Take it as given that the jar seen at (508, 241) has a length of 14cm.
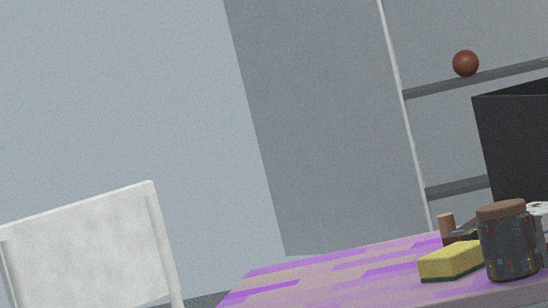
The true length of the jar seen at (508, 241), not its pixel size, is 14cm.
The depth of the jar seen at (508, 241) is 282cm.
